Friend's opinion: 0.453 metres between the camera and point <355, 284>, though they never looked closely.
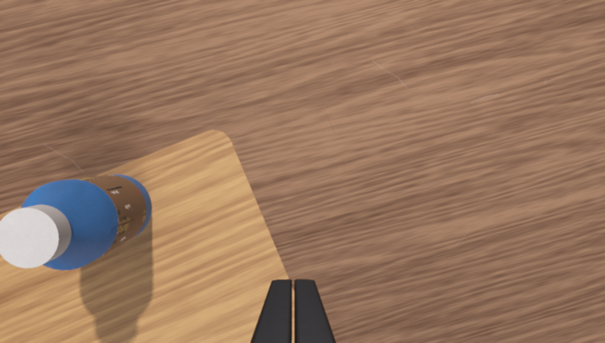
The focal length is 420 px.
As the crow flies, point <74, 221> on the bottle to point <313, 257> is 0.181 metres.
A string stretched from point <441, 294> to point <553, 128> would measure 0.169 metres.
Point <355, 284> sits 0.344 metres from the camera.
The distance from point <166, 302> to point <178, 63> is 0.189 metres.
